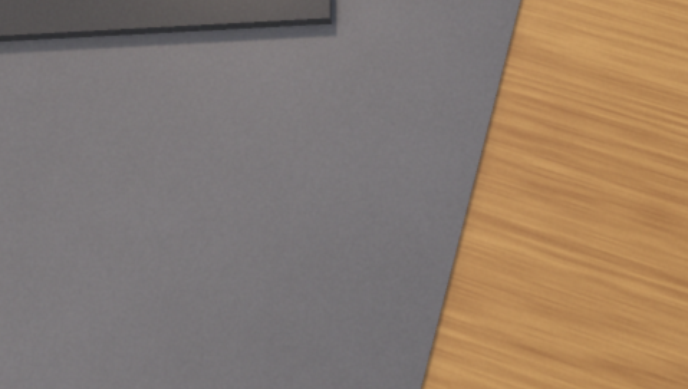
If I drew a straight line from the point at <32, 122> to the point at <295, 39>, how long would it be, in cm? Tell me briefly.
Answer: A straight line from the point at <32, 122> to the point at <295, 39> would be 4.6cm long.
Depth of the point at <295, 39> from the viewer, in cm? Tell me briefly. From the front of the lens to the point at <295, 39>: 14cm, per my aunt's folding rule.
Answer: Seen from the camera, the point at <295, 39> lies at a depth of 14cm.
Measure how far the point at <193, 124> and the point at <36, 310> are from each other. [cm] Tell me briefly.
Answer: A string stretched from the point at <193, 124> to the point at <36, 310> would measure 3.9cm.
